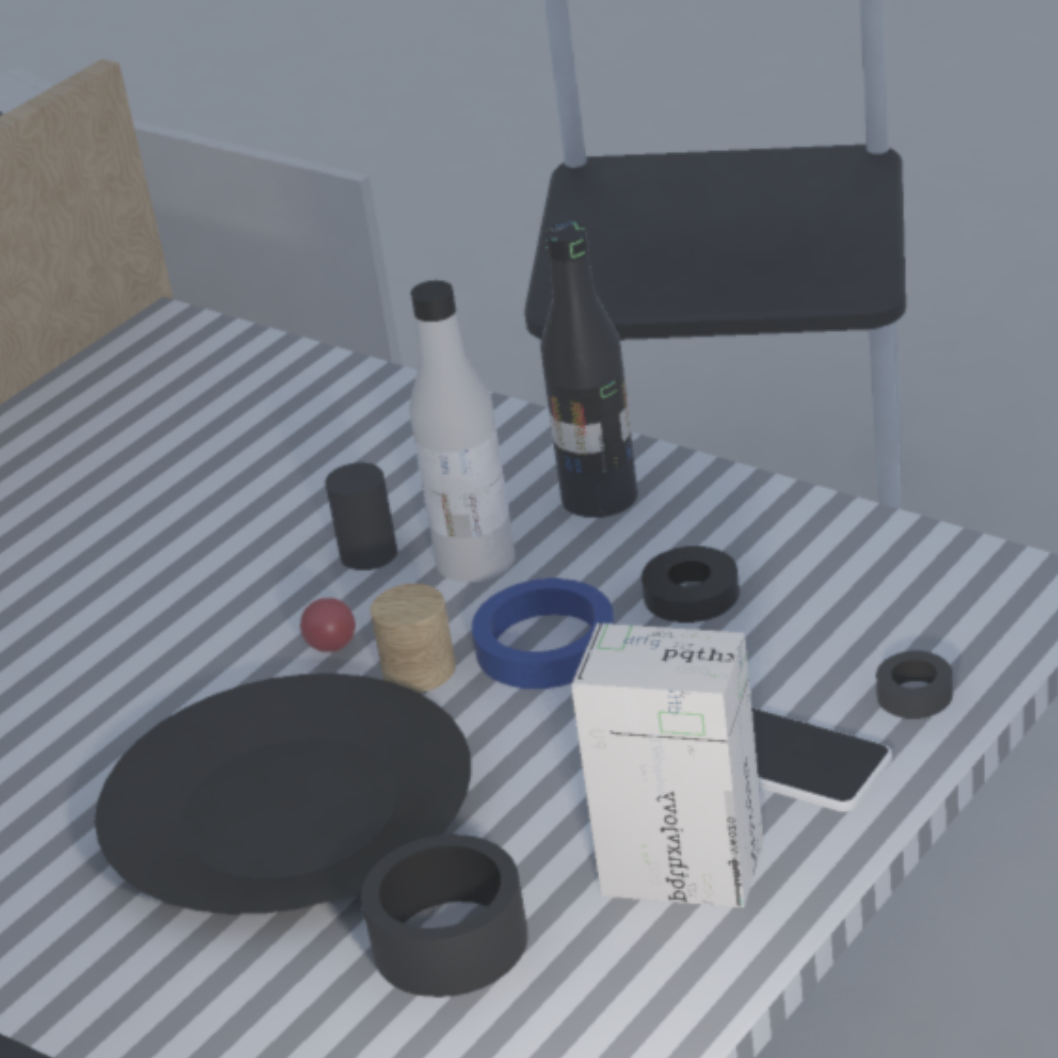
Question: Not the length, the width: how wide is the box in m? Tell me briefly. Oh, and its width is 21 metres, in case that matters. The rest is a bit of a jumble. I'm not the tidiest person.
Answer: Roughly 0.11 metres. The 21 metres figure must have the wrong number or unit.

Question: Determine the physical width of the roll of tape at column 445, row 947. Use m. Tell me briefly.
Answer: Just about 0.09 metres.

